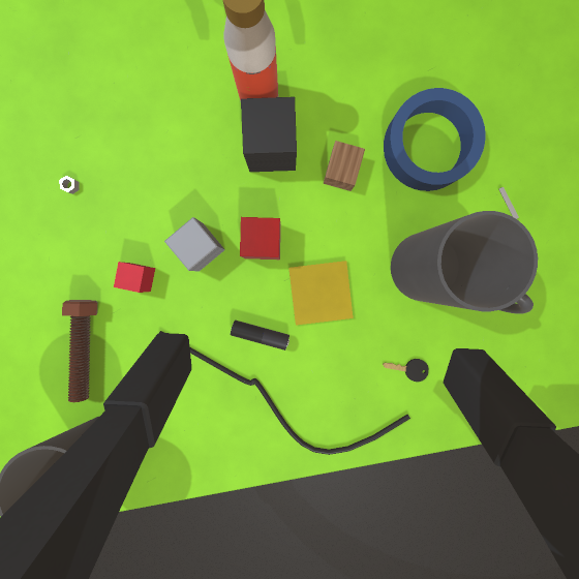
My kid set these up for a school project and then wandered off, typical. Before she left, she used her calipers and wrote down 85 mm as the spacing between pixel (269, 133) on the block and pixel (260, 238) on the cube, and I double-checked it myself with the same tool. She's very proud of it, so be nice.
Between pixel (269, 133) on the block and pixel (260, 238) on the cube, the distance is 85 mm.
